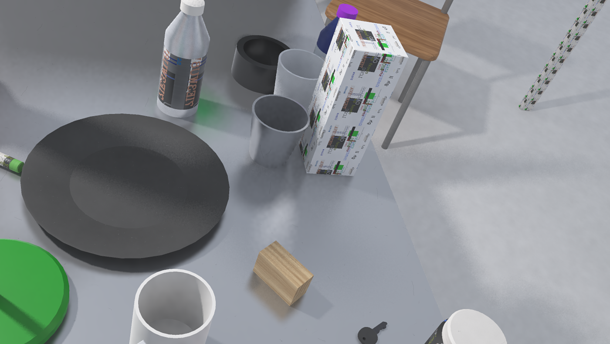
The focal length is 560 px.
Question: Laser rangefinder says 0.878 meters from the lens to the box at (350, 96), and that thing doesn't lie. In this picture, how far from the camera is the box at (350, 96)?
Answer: 0.878 meters

